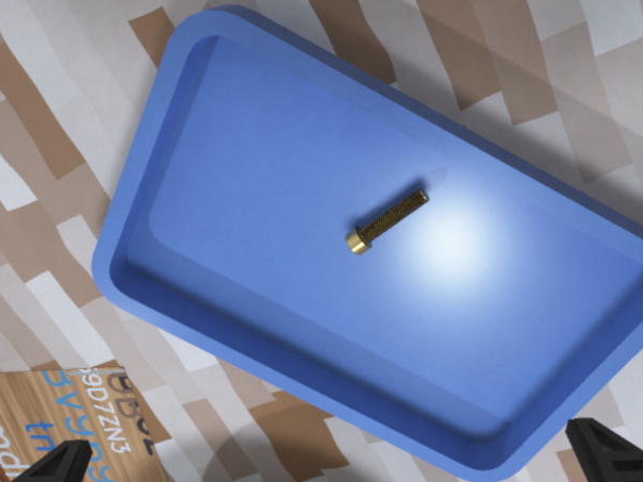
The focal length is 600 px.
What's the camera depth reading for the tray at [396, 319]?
9.2 in

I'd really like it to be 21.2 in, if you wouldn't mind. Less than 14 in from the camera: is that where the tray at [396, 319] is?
Yes

